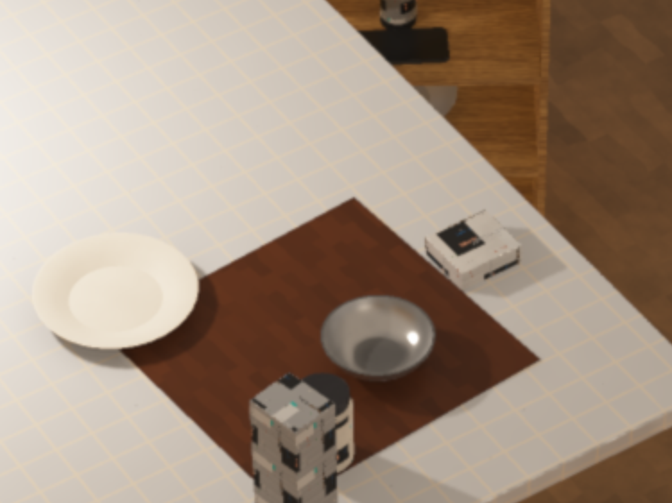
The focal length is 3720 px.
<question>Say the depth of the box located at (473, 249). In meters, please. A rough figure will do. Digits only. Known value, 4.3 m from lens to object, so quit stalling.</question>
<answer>4.3</answer>
